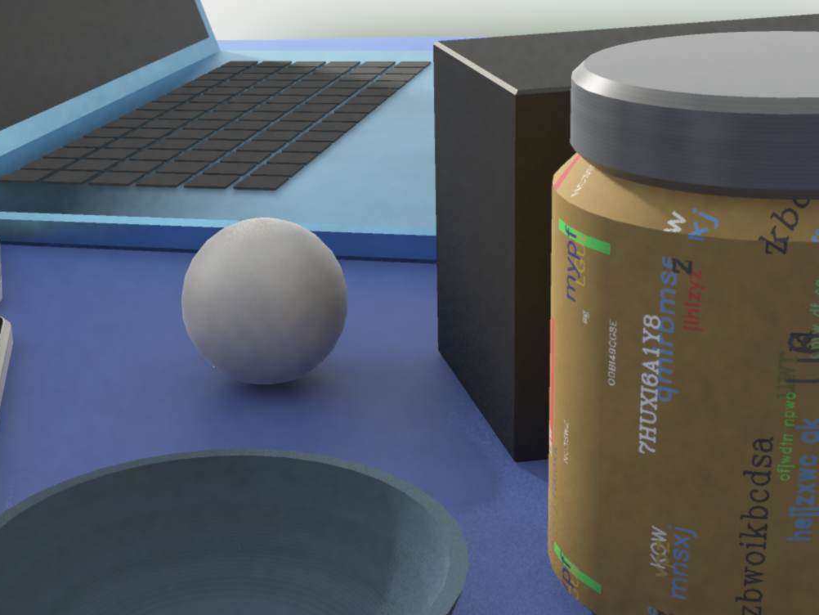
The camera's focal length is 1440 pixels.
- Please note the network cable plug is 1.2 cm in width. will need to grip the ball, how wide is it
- ~4.1 cm
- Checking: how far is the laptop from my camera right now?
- ~62.8 cm
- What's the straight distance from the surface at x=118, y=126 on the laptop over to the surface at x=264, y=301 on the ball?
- ~30.2 cm
